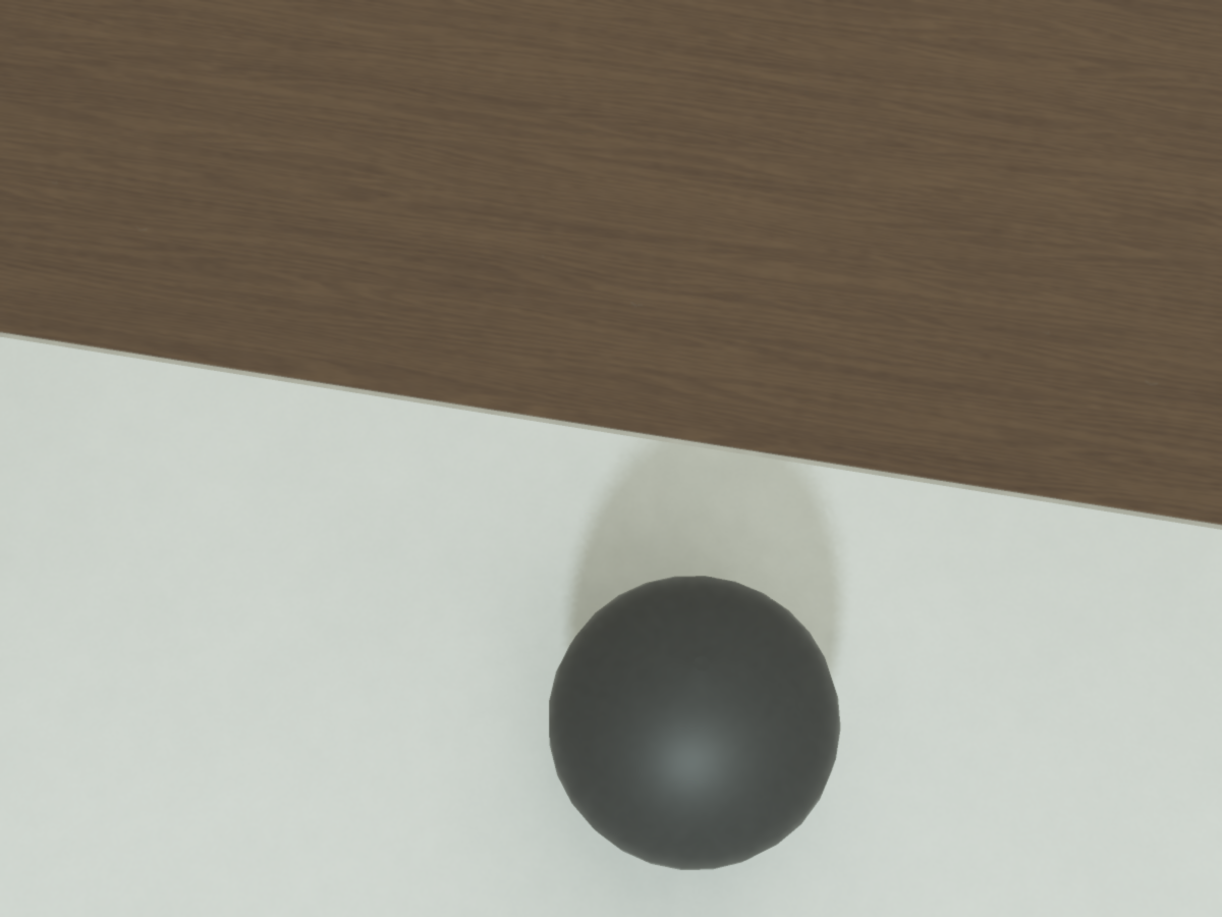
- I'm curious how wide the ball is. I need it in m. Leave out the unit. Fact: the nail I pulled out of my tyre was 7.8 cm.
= 0.038
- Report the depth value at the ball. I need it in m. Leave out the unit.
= 0.237
